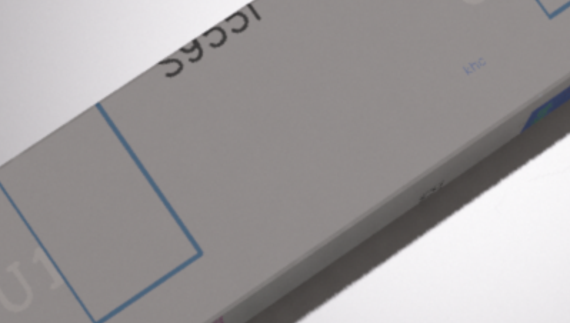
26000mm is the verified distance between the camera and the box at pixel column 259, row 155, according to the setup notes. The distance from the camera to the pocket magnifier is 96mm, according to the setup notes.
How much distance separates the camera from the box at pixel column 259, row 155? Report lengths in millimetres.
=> It looks closer to 417mm, so I'd double-check that 26000mm.
